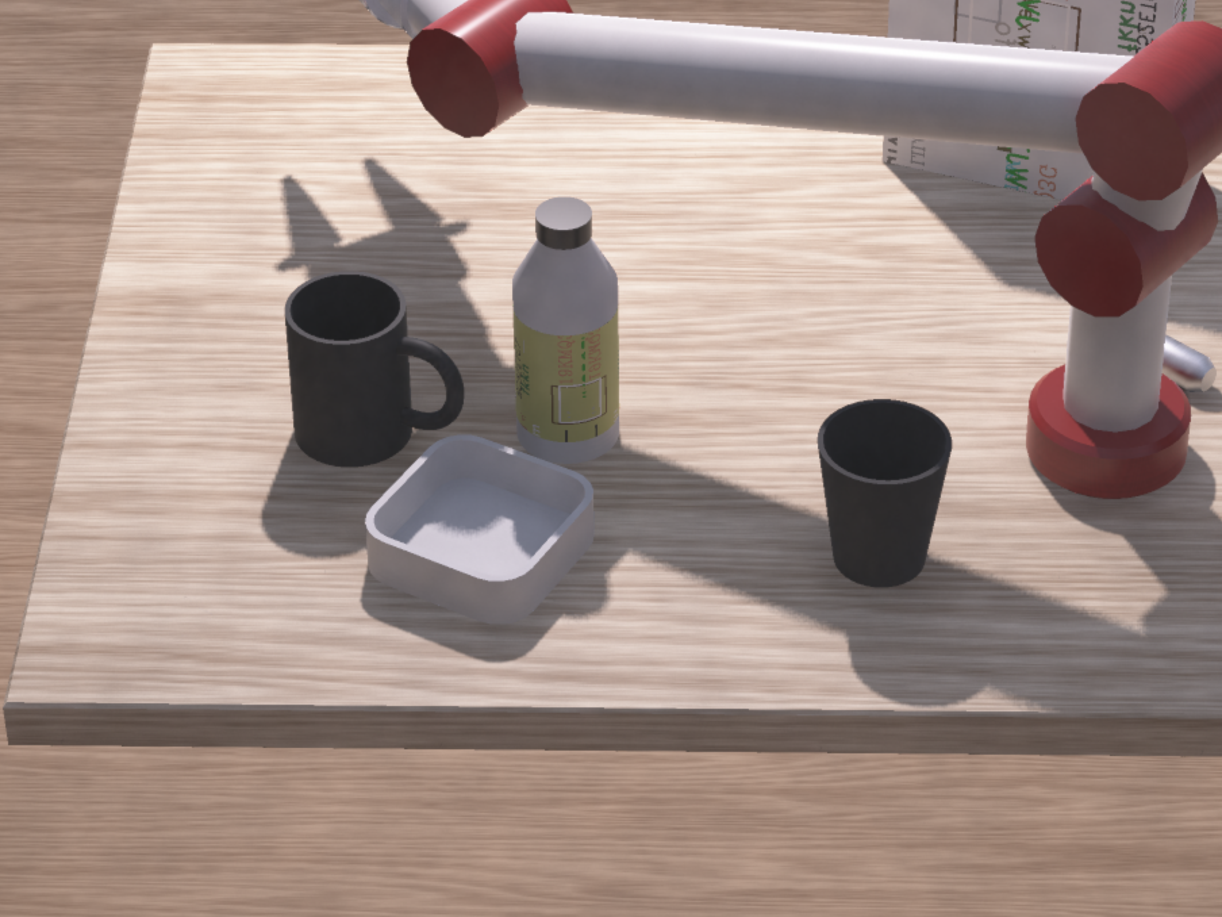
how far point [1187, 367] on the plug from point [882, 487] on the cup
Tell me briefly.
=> Roughly 0.26 metres in a straight line.
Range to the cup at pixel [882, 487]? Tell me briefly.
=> Maybe 1.87 metres.
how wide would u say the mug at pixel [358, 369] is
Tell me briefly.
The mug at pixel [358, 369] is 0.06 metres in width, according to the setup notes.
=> 0.06 metres wide.
